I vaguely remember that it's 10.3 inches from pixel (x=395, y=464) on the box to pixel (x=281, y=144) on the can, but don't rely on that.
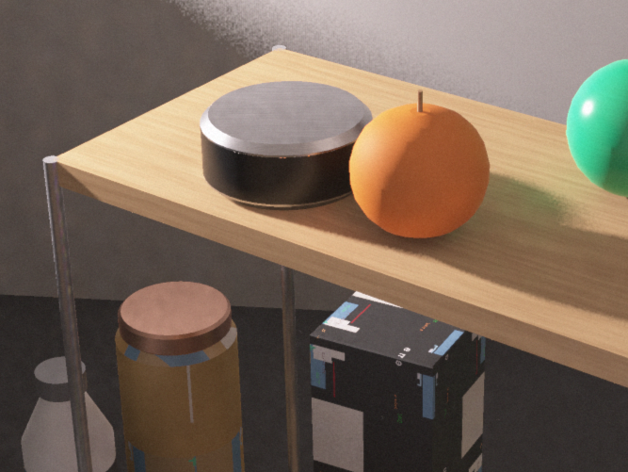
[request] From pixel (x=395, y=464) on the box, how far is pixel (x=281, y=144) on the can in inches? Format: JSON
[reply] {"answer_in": 8.6}
